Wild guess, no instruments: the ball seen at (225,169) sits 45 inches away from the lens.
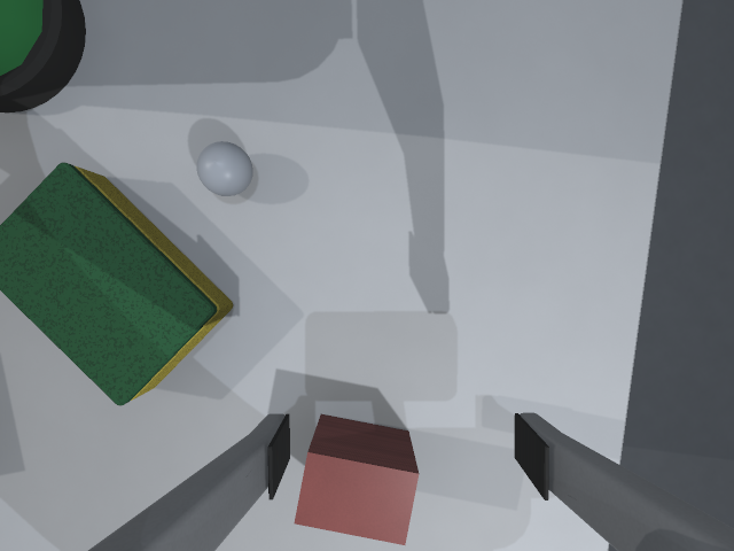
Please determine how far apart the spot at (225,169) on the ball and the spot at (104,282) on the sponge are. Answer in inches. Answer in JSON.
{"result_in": 3.2}

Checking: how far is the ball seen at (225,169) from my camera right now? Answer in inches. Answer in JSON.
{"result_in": 7.6}

